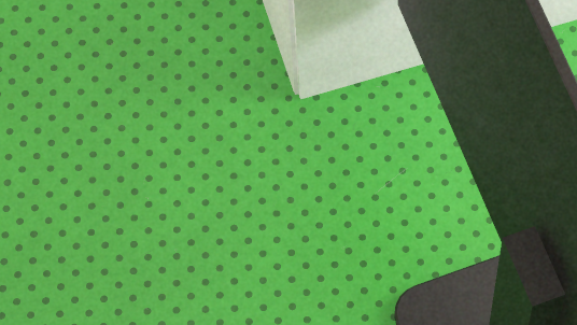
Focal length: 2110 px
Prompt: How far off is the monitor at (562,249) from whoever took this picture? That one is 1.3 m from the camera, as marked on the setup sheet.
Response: 1.3 m from the camera.

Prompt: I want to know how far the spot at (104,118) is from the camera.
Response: 1.67 m from the camera.

